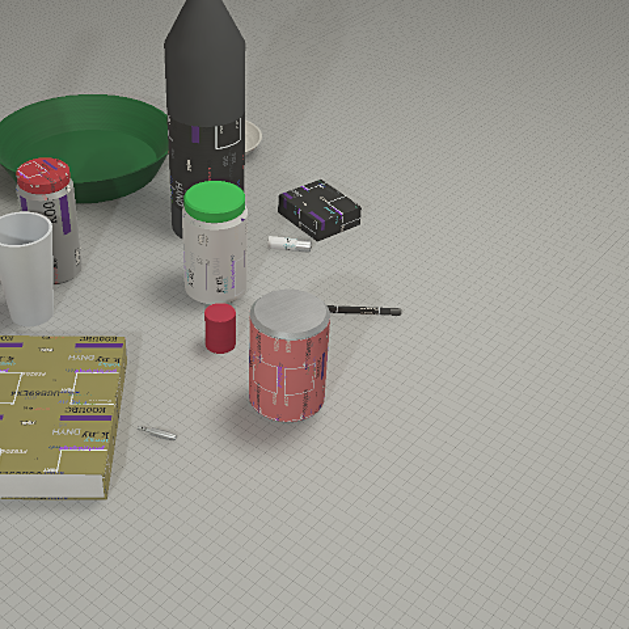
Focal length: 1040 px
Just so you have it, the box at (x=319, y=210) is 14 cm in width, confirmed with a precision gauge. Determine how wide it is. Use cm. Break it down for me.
True size = 14.0 cm, as given
So the width is 14.0 cm.
